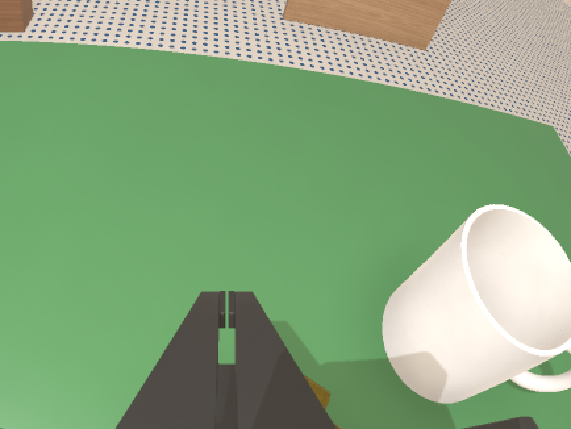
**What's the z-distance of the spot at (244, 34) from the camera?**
Approx. 1897 mm

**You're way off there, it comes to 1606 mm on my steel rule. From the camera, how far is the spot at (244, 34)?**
1606 mm

